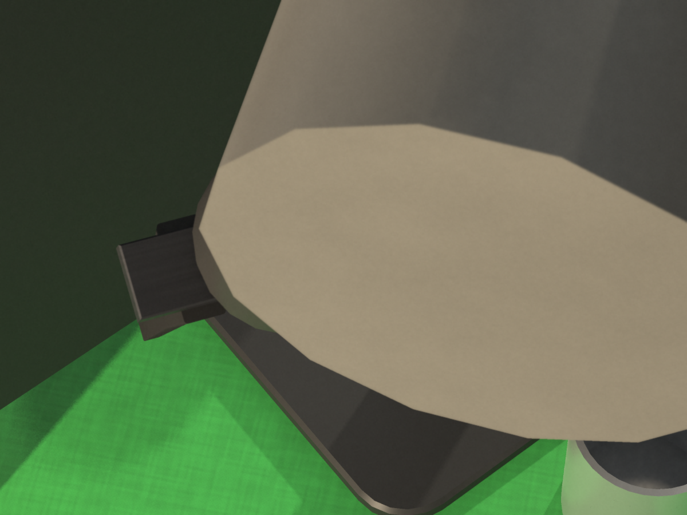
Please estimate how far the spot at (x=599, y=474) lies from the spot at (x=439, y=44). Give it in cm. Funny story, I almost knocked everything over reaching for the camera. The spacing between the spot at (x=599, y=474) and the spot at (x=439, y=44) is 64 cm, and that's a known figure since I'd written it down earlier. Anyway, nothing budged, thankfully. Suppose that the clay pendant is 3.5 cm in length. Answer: 64 cm
